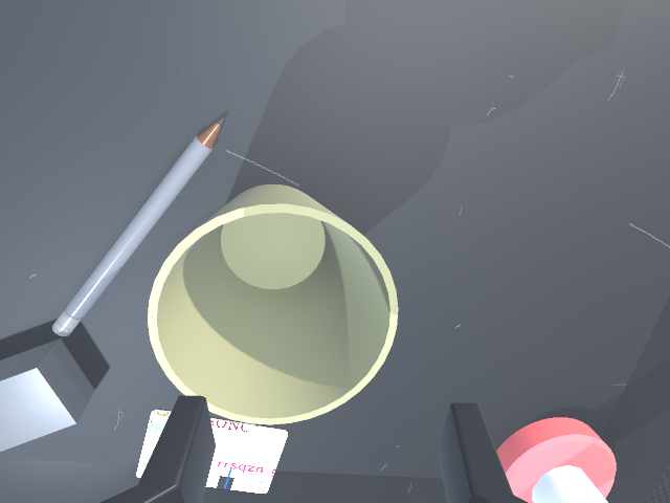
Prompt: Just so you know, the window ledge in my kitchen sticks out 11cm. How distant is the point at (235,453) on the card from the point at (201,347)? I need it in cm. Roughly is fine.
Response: 14cm

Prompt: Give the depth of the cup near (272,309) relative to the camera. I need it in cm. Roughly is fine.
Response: 24cm

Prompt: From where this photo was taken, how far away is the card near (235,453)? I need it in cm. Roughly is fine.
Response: 30cm

